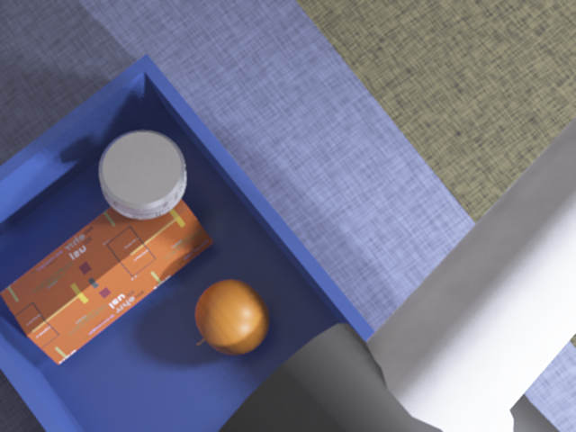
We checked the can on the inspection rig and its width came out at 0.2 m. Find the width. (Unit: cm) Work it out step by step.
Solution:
Real size = 20.0 cm (given)
Answer: 20.0 cm
